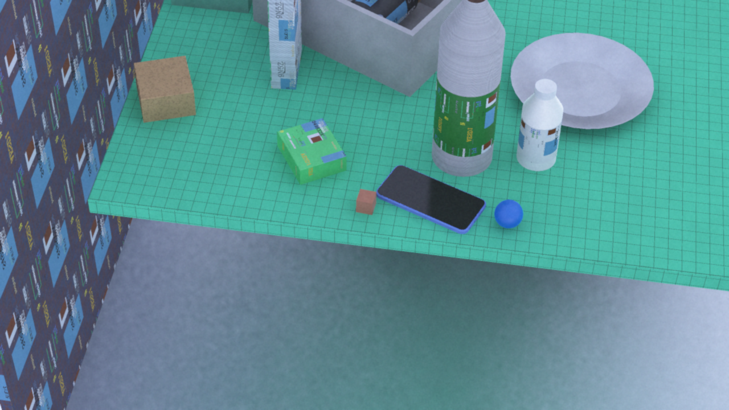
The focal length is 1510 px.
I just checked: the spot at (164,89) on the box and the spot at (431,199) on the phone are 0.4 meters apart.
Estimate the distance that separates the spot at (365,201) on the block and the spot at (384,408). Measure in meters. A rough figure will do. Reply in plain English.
Straight line: 0.8 meters.

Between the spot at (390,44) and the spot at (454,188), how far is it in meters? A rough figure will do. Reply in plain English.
0.2 meters

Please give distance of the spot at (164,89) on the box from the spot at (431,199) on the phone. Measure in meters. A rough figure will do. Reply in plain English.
0.4 meters

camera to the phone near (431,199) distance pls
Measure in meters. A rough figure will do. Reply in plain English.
2 meters.

